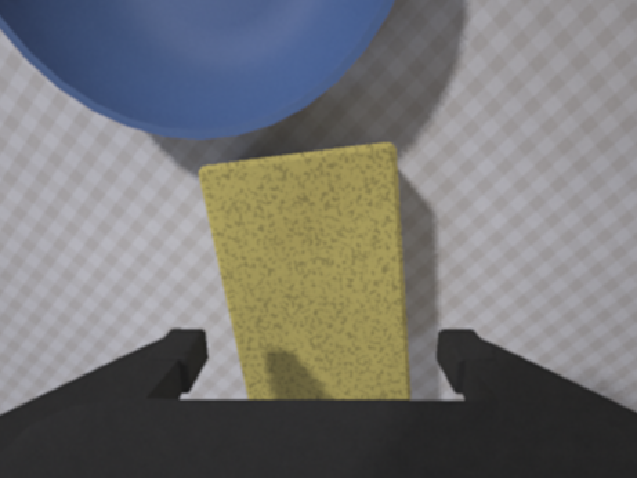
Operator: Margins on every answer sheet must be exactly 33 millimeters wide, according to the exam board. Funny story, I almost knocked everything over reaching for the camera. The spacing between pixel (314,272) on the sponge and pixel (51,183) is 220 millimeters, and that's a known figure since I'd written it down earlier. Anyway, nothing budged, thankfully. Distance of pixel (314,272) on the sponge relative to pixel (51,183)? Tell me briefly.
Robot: From what you told me, 220 millimeters.
